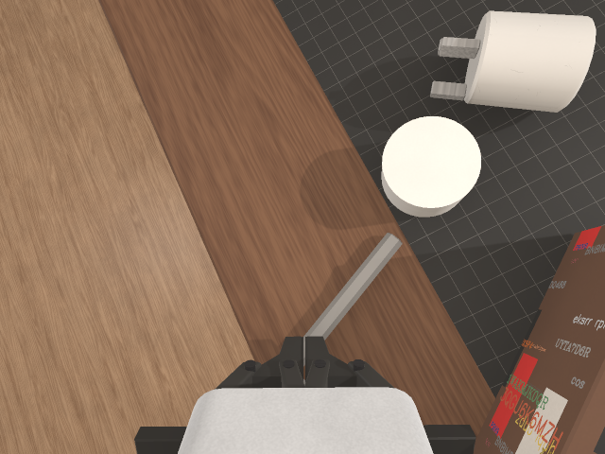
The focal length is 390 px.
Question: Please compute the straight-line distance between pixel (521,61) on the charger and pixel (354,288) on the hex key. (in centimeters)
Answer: 11.7 cm

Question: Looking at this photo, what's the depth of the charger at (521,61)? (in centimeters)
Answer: 15.4 cm

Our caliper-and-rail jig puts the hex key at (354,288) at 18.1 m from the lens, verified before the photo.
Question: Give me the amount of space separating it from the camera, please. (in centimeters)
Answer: I think there's been a mix-up: it looks like 18.1 cm, not 18.1 m.

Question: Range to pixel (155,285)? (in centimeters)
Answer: 100.8 cm

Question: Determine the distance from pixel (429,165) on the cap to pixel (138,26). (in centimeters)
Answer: 19.5 cm

